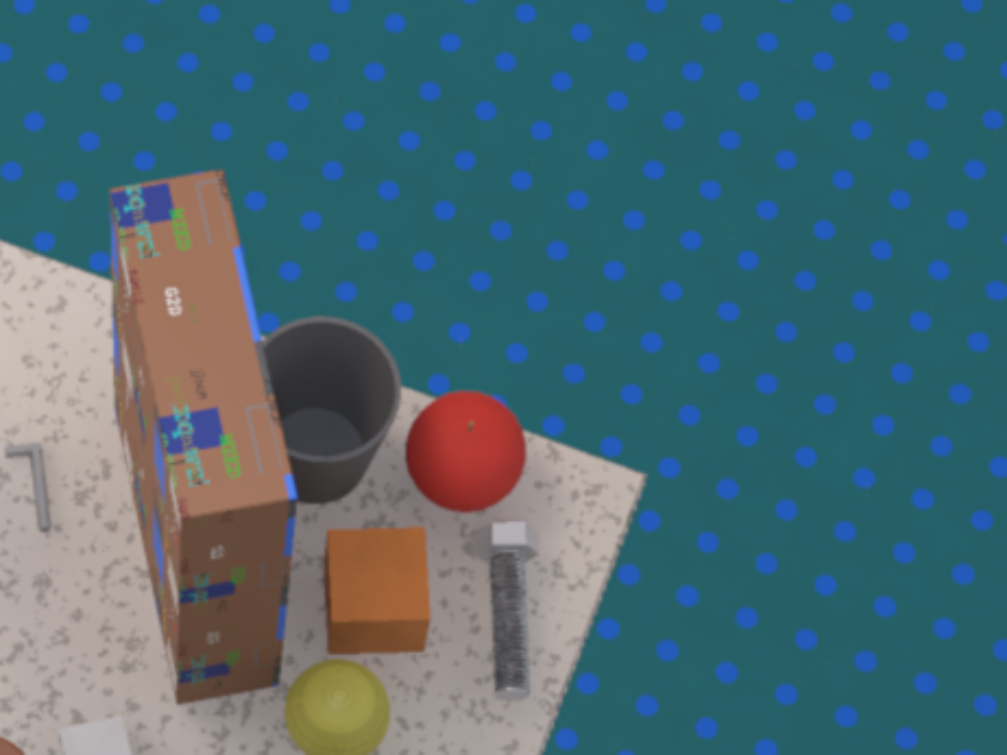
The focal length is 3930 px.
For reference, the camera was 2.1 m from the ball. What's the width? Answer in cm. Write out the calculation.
Distance = 210.0 cm (your figure)
Opposite edges: (300, 674), (374, 748)
Size in pixels = sqrt((374 - 300)^2 + (748 - 674)^2) = 105 px
Actual size = distance * size in pixels / focal length = 210.0 * 105 / 3930 = 5.6 cm
